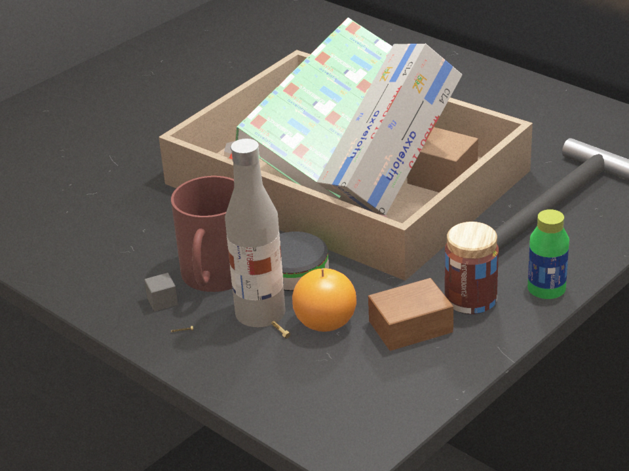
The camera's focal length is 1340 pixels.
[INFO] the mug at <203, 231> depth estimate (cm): 158
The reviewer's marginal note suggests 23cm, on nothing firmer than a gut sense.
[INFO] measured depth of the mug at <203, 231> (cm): 158
